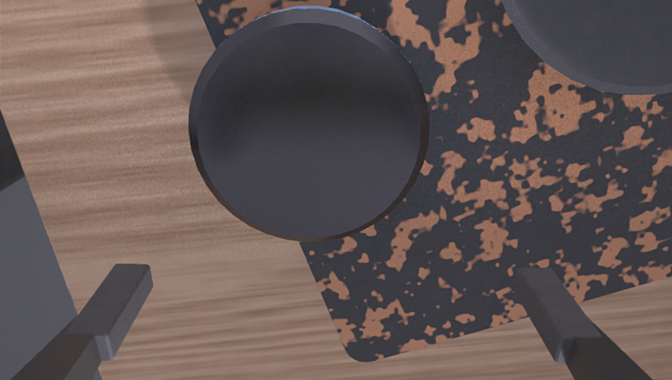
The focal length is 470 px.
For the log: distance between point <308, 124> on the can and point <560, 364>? Estimated: 19.7 cm.
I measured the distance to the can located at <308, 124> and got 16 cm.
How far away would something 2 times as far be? That comes to 32 cm.
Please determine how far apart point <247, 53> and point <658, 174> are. I get 18.4 cm.
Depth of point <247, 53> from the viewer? 15 cm from the camera.
